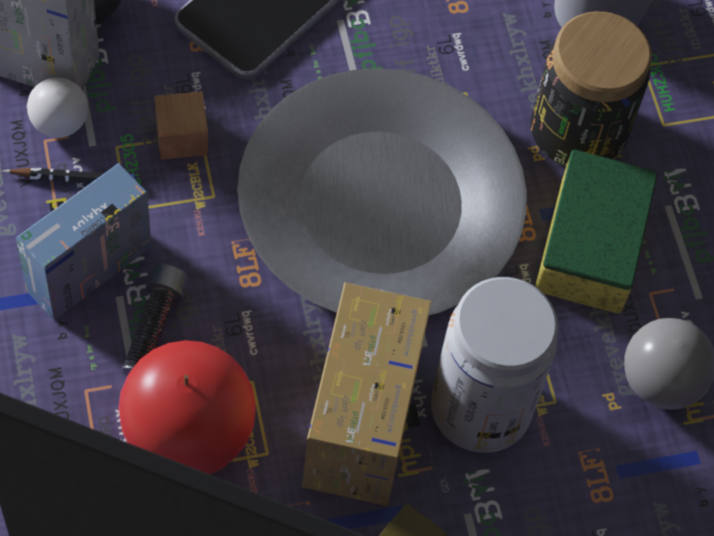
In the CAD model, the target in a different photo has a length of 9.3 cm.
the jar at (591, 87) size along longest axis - 10.9 cm.
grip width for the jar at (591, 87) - 6.5 cm.
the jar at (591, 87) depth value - 119.4 cm.
